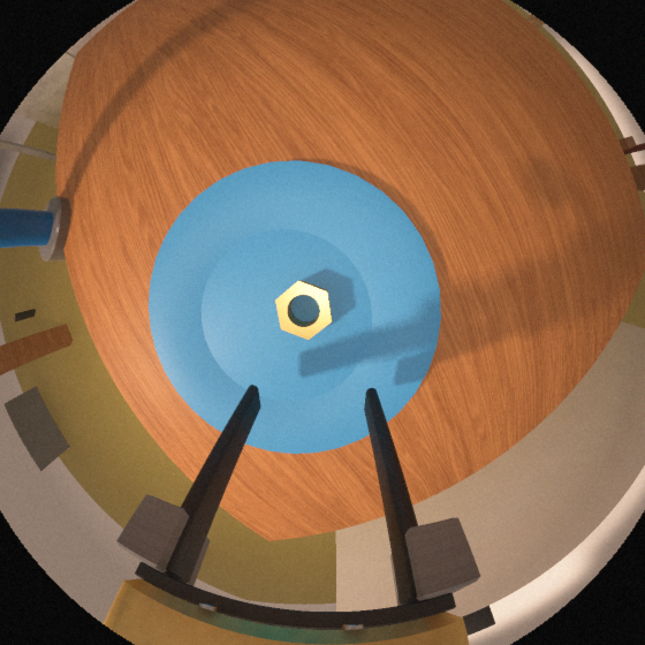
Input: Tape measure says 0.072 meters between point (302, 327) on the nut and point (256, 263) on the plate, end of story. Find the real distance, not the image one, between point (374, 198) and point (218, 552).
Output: about 3.698 meters
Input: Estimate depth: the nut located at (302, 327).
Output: about 0.184 meters
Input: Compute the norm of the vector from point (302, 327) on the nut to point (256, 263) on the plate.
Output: 0.072 meters
